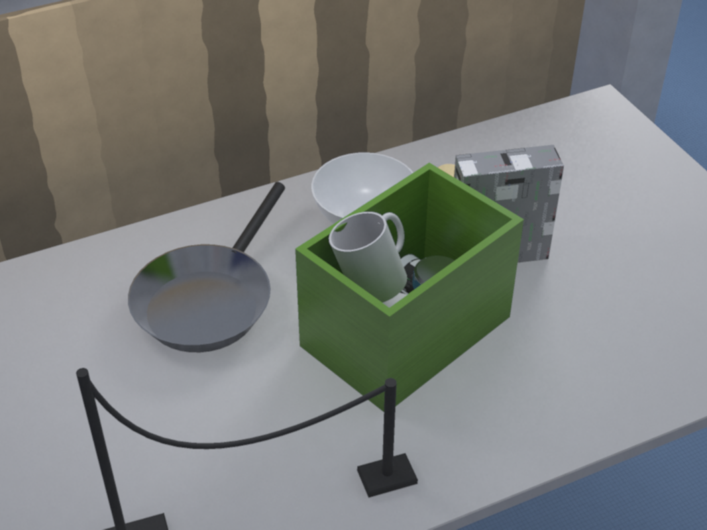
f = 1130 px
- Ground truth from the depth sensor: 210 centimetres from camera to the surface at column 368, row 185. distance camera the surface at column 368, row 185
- 210 centimetres
